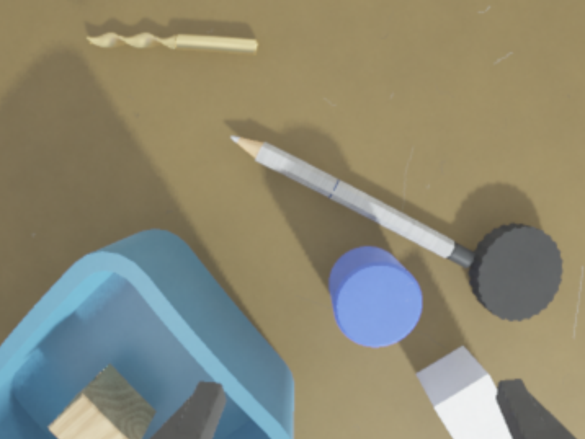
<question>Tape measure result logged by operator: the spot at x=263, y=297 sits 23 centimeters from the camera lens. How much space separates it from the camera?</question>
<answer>You said it's 23 centimeters.</answer>
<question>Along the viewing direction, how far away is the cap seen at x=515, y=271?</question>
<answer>The depth is 21 centimeters.</answer>
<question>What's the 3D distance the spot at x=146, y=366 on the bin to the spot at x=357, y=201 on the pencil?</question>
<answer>15 centimeters</answer>
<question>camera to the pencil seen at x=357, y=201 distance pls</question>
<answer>That's 21 centimeters.</answer>
